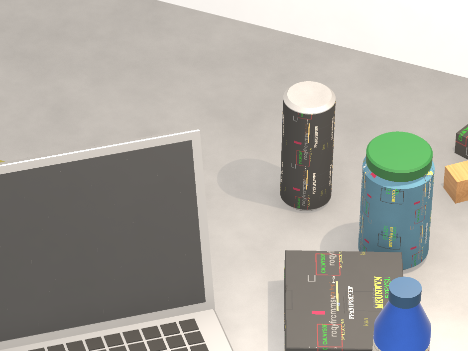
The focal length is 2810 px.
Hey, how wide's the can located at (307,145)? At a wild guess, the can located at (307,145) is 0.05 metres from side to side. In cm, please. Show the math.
Depth ≈ 285.6 cm
Edge pixels: (282, 145), (333, 146)
Apparent size = √((333 - 282)² + (146 - 145)²) = 51 px
True size = depth × apparent size / focal length = 285.6 × 51 / 2810 = 5.2 cm
